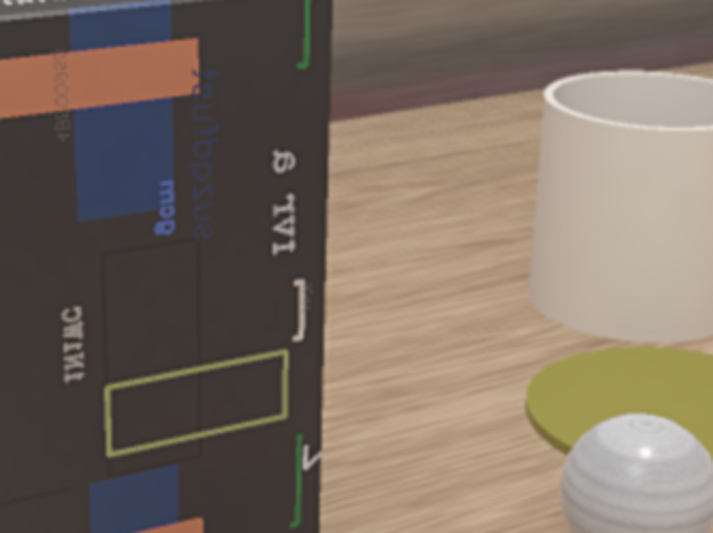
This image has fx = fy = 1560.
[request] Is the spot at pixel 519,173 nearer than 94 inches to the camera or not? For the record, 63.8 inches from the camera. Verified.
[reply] Yes.
